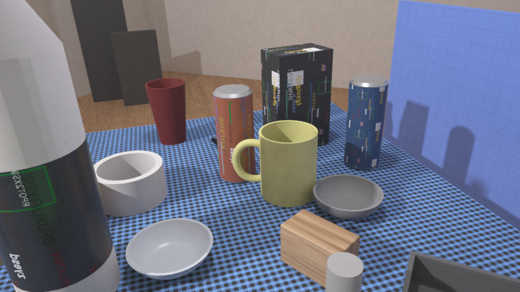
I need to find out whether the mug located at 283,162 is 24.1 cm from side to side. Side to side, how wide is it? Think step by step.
Depth ~ 48.7 cm
Edges: (232, 161), (316, 164)
Size in the image = sqrt((316 - 232)**2 + (164 - 161)**2) = 84 px
Focal length ~ 380 px
Real size = depth * size in the image / focal length = 48.7 * 84 / 380 = 10.8 cm
